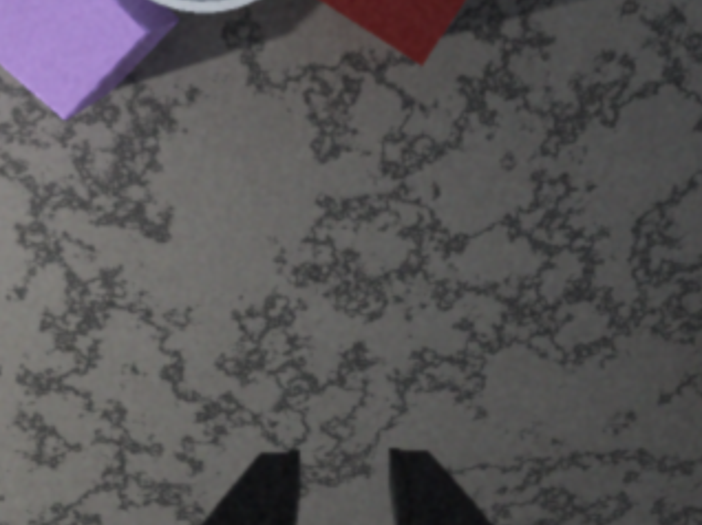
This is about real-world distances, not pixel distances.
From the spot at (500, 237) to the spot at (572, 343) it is 9.5 cm.
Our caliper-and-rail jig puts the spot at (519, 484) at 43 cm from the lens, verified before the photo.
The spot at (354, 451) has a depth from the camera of 40.1 cm.
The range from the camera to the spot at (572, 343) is 37.5 cm.
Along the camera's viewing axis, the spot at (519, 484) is 43 cm out.
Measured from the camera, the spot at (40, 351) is 34.2 cm away.
